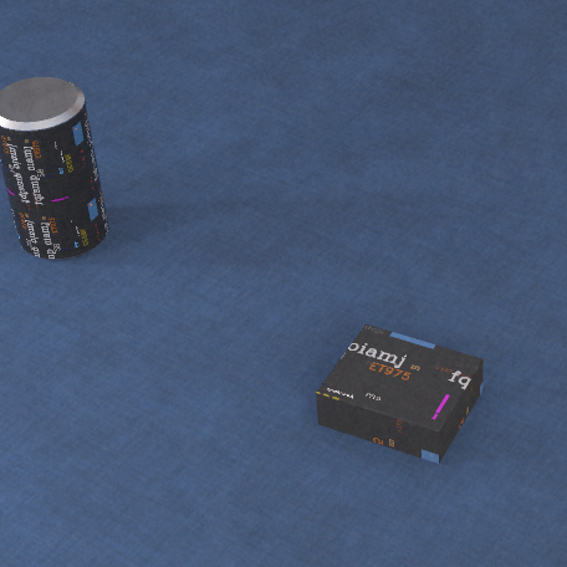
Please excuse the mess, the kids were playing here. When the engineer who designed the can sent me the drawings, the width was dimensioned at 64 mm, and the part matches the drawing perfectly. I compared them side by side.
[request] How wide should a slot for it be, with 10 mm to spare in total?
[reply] 74 mm
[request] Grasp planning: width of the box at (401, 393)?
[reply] 91 mm
